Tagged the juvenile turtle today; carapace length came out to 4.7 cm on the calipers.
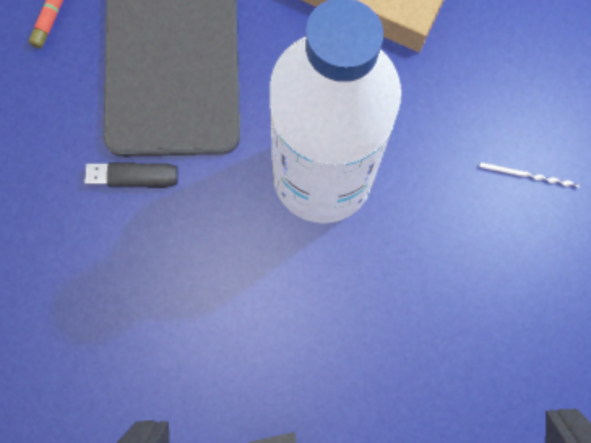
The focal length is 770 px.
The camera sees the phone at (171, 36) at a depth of 47 cm.
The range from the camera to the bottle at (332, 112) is 32 cm.
